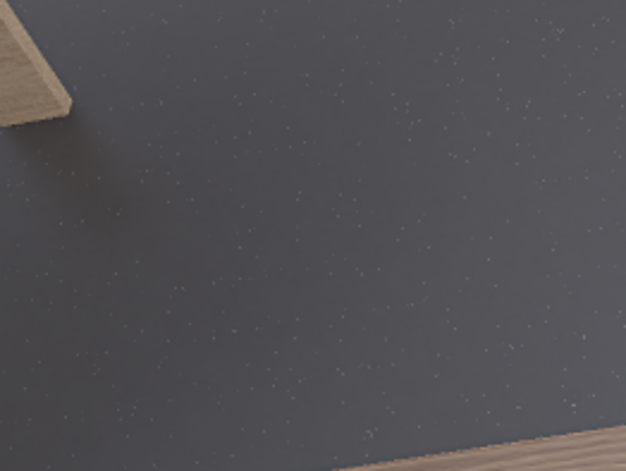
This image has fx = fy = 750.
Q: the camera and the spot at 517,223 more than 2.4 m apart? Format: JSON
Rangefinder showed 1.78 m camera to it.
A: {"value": false}
